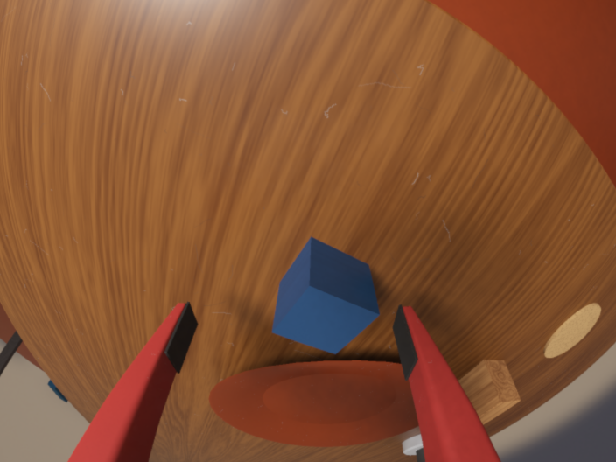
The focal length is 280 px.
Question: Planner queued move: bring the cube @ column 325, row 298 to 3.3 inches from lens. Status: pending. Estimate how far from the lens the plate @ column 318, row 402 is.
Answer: 9.5 inches

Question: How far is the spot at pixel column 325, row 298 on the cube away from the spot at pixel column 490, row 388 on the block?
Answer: 8.3 inches

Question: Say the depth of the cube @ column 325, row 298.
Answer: 4.5 inches

